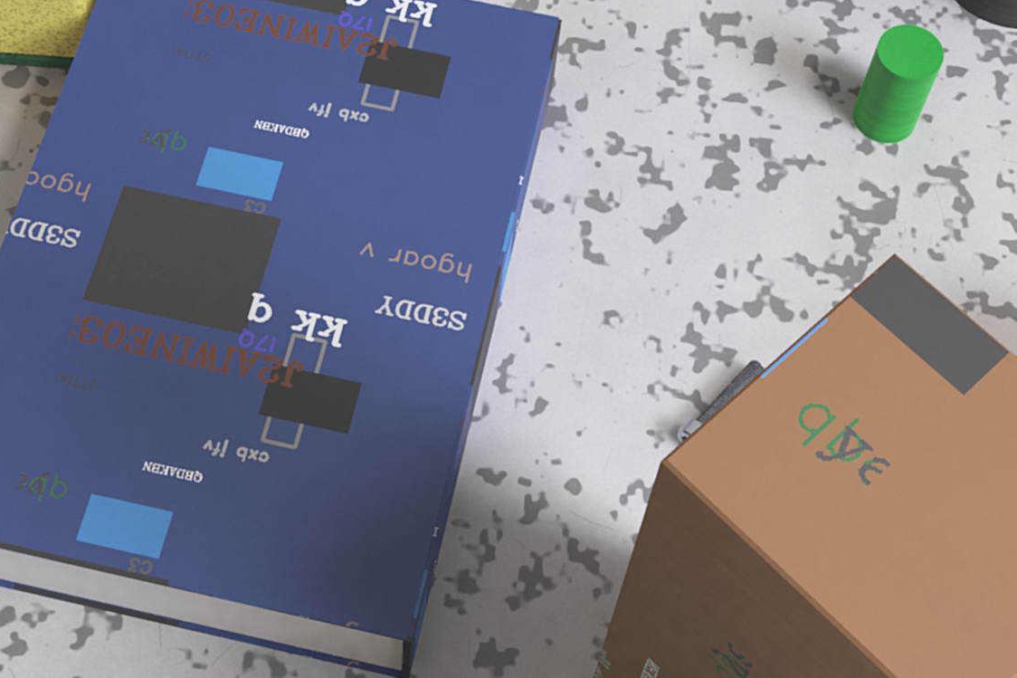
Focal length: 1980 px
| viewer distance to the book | 56.8 cm. |
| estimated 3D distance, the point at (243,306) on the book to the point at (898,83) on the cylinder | 21.5 cm. |
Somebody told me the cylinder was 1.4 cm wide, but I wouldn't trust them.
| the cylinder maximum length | 4 cm. |
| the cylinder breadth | 2 cm. |
